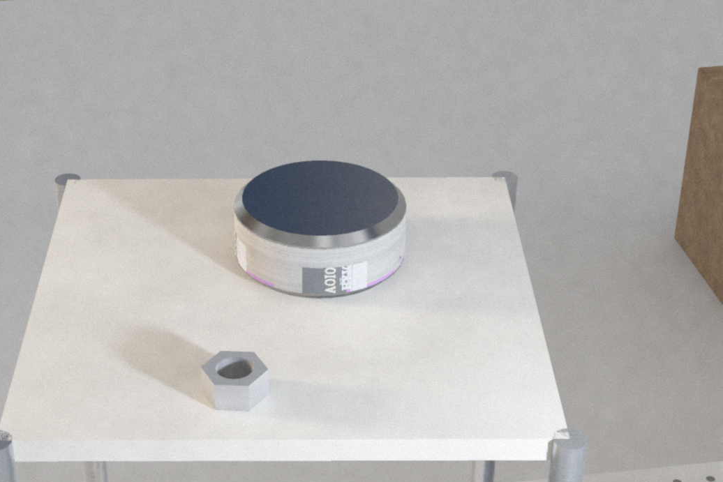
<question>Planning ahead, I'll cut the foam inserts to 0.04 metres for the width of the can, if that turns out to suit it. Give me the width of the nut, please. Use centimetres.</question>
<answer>2.9 cm</answer>
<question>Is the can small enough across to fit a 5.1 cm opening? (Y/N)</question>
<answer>N</answer>
